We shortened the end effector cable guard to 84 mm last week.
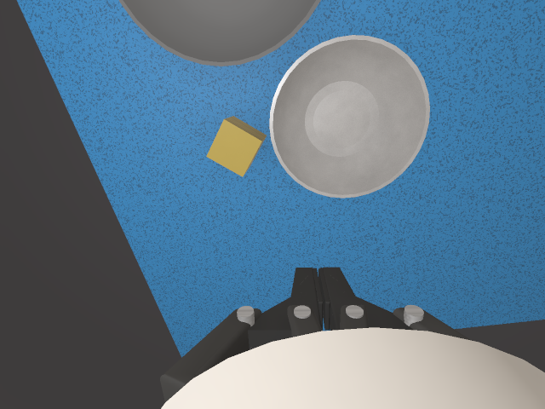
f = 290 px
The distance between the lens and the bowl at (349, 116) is 271 mm.
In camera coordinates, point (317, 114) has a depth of 273 mm.
